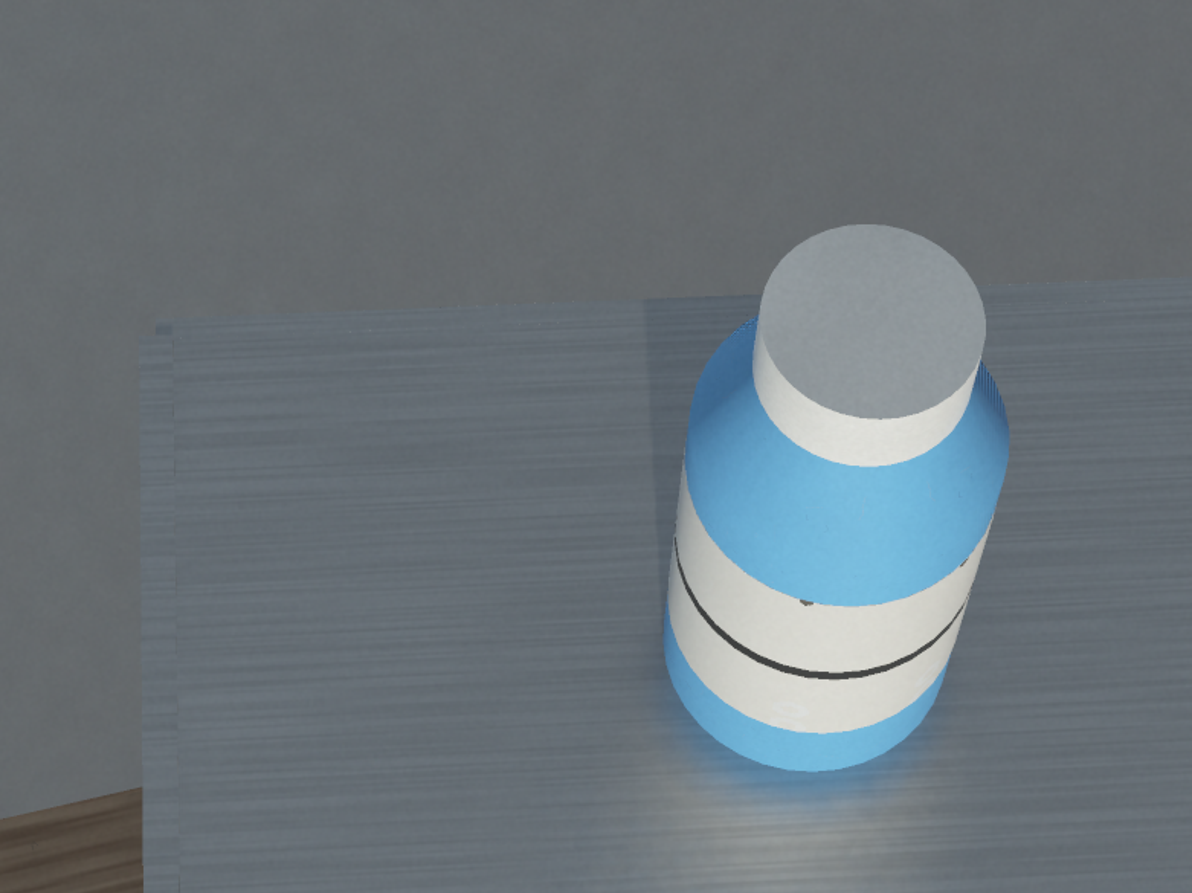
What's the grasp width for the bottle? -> 0.04 meters
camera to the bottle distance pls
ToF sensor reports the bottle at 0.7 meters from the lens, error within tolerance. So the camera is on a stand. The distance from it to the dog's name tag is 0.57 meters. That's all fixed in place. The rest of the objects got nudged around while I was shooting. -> 0.7 meters
